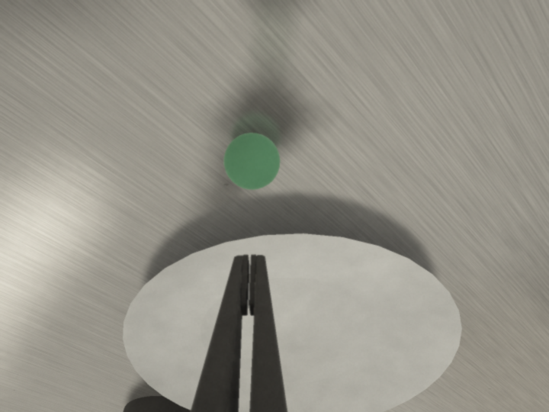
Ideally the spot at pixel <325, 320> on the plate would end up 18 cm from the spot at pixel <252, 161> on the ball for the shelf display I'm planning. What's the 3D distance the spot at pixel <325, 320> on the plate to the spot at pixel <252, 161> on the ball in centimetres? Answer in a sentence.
They're about 16.1 cm apart.
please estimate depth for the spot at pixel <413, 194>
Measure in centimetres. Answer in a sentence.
It's 19 cm away.
